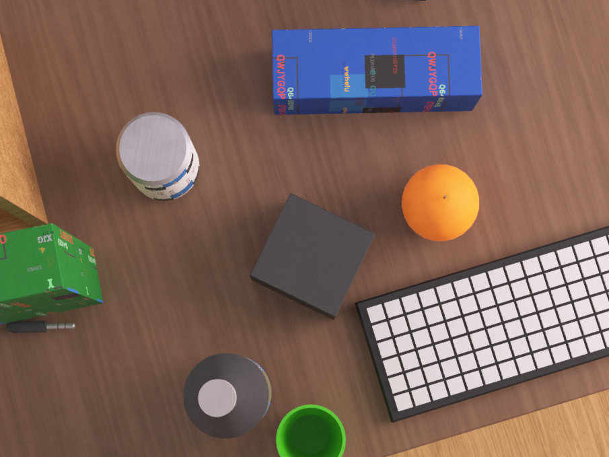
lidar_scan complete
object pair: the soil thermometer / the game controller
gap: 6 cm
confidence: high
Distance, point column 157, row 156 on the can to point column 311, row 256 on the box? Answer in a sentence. In the real scene, point column 157, row 156 on the can and point column 311, row 256 on the box are separated by 18.4 cm, point to point.
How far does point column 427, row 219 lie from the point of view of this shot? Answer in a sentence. The z-distance from the camera to point column 427, row 219 is 123.1 cm.
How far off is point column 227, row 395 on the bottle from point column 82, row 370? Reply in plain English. Straight-line distance, point column 227, row 395 on the bottle to point column 82, row 370: 34.6 cm.
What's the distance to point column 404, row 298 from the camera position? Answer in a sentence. The distance from the camera to point column 404, row 298 is 127 cm.
